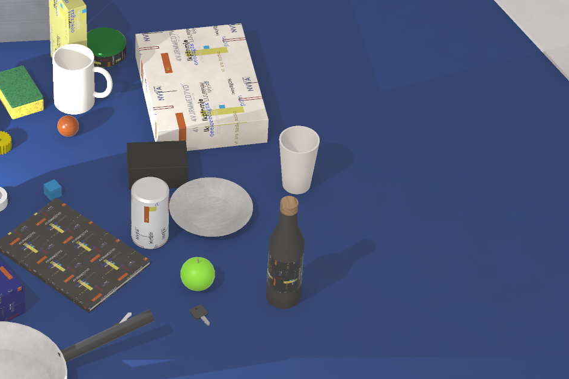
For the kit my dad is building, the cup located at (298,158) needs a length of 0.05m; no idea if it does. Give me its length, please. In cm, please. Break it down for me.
Distance from the camera ≈ 425.7 cm
Opposite edges: (299, 126), (299, 193)
Size in pixels = 193 - 126 = 67 px
Focal length ≈ 2360 px
Physical size = distance from the camera × size in pixels / focal length = 425.7 × 67 / 2360 = 12.1 cm
